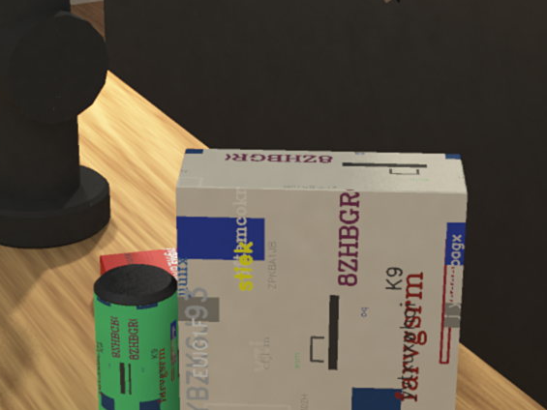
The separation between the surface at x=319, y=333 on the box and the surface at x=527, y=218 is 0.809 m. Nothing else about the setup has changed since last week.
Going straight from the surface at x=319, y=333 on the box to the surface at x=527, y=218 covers 0.809 m.
